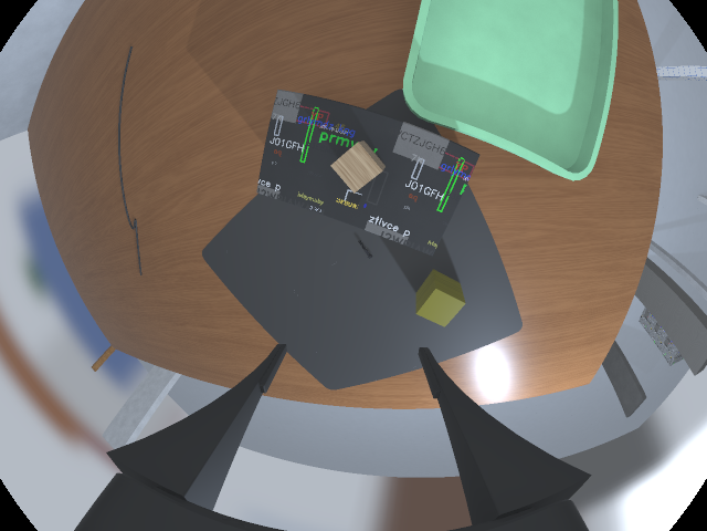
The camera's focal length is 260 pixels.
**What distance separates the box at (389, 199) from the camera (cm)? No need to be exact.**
16

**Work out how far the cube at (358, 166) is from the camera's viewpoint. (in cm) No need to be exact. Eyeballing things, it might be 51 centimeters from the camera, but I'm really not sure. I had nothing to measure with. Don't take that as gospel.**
13

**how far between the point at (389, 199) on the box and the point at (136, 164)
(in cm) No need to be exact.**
36

